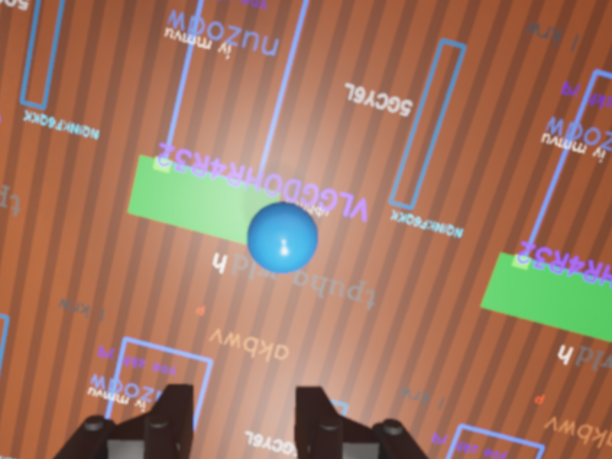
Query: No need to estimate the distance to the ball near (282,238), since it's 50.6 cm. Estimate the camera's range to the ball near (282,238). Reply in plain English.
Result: The ball near (282,238) has a depth from the camera of 50.6 cm.
